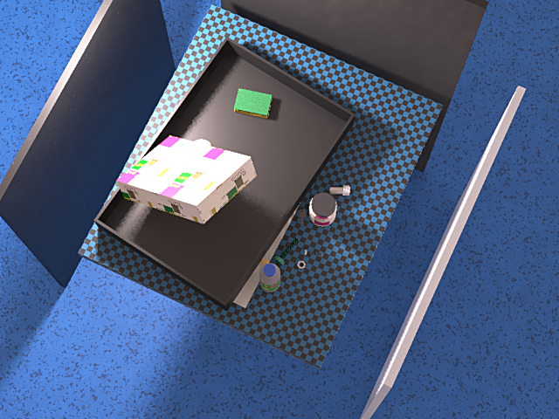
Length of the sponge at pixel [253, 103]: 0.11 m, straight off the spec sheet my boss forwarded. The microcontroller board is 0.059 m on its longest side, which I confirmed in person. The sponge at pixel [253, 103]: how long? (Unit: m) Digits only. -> 0.11
